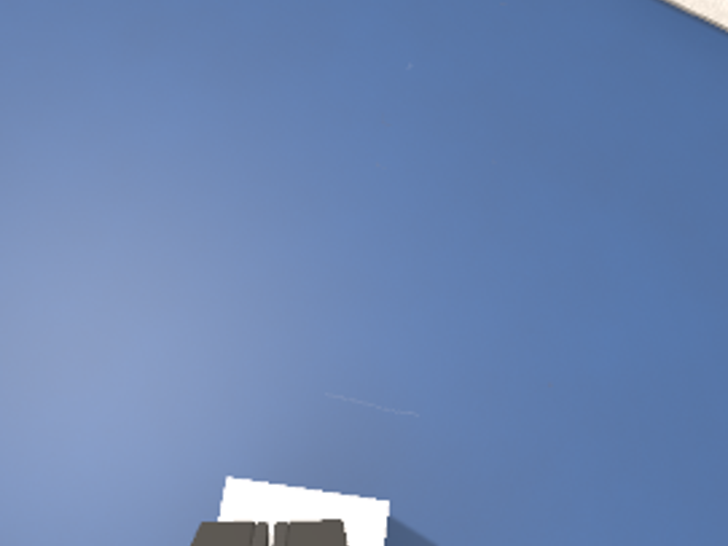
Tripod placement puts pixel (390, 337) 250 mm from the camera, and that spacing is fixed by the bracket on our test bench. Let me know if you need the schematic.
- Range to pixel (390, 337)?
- 250 mm.
